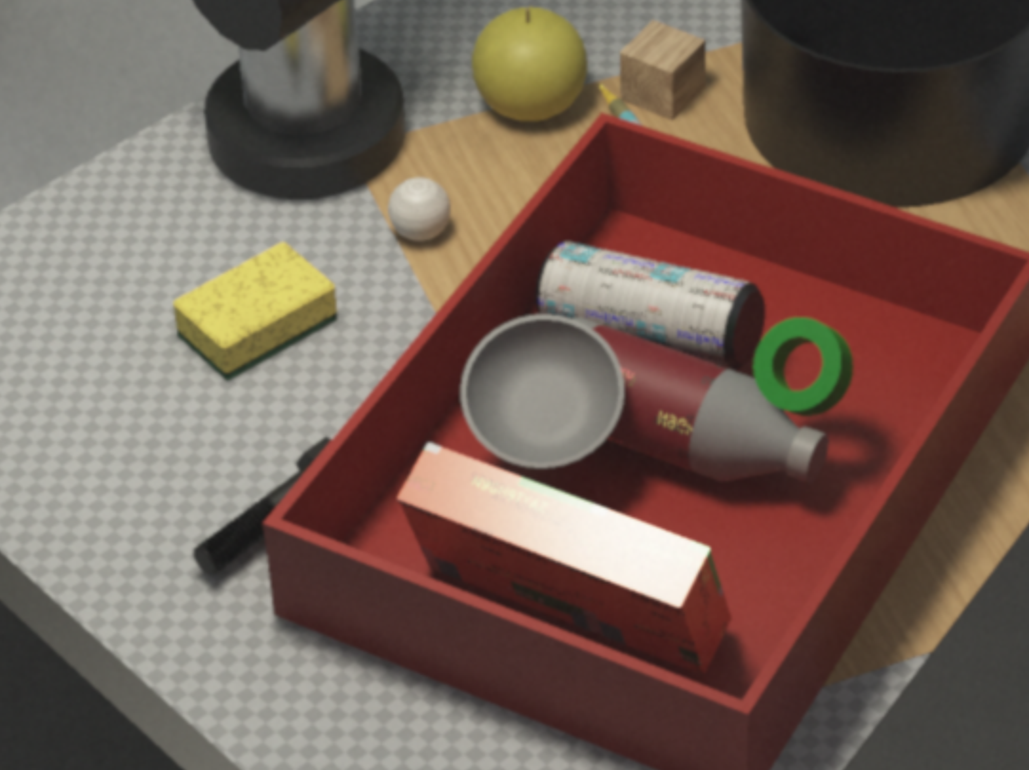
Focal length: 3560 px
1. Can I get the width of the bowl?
0.09m
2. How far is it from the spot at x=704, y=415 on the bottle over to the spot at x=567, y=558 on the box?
0.16m
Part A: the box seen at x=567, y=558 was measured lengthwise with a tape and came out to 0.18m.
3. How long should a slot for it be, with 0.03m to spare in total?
0.21m
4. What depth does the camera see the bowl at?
1.93m
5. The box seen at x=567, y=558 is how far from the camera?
1.79m
